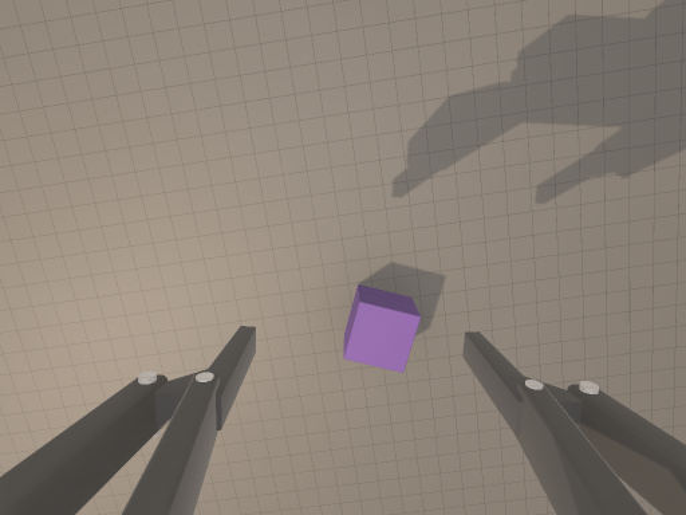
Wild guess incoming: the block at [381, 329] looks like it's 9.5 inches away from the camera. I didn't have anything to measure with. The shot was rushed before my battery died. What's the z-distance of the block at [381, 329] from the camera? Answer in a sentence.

It's about 9.4 inches away.

